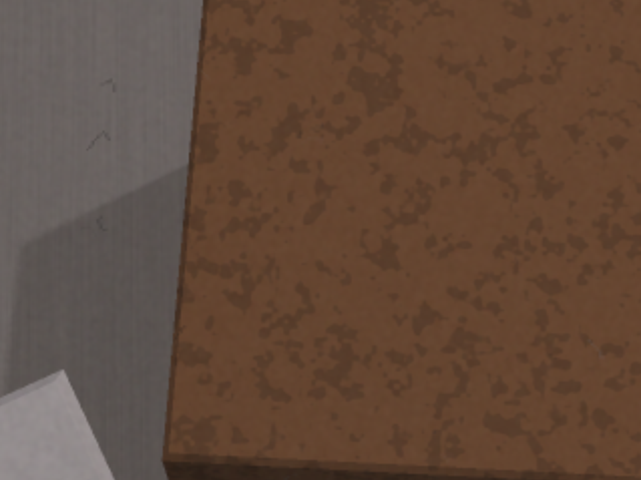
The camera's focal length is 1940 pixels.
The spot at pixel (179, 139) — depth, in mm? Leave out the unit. 312
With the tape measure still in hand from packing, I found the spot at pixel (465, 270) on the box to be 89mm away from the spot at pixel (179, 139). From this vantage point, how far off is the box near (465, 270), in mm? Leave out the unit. 236
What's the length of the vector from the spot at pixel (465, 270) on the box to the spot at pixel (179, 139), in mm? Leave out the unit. 89
